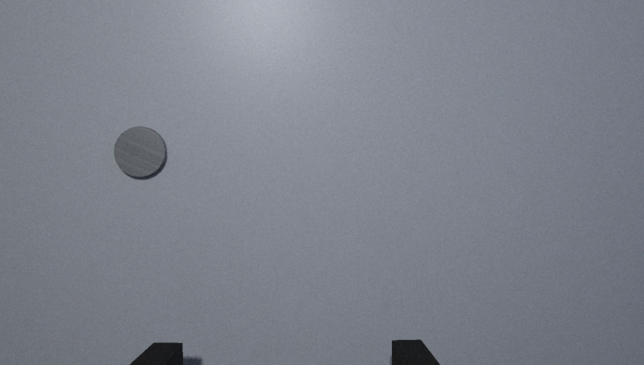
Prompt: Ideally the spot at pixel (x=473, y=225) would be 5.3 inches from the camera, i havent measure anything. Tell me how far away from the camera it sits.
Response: 6.2 inches

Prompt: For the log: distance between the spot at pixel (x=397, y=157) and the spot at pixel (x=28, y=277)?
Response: 6 inches

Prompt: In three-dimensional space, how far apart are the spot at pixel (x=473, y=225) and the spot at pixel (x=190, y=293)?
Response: 4.6 inches

